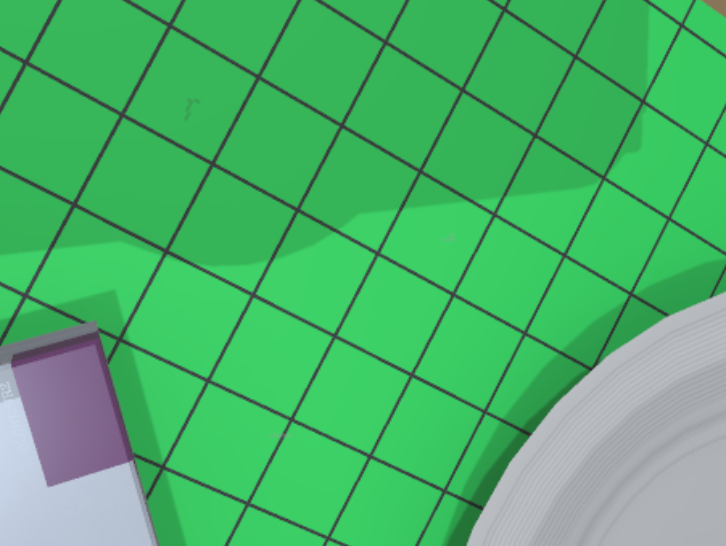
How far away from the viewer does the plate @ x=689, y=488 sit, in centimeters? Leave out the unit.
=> 23.5
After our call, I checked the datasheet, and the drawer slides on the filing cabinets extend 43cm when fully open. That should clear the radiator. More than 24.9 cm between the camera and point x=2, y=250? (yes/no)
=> No
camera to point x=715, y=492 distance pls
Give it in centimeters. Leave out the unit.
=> 23.7
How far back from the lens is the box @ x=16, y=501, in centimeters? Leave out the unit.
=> 17.4
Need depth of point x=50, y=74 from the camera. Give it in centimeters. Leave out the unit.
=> 18.8
